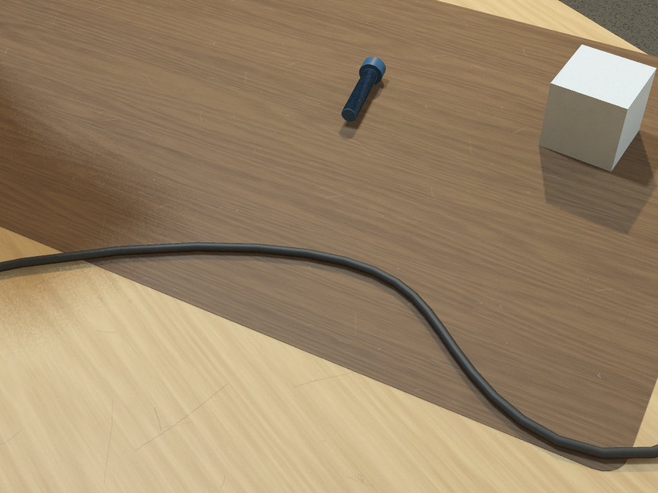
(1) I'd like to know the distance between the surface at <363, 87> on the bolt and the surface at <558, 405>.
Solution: 25 cm
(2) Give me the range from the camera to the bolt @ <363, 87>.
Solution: 63 cm
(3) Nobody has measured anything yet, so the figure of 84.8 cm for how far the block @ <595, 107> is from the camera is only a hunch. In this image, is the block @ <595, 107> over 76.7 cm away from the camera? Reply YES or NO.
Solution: NO
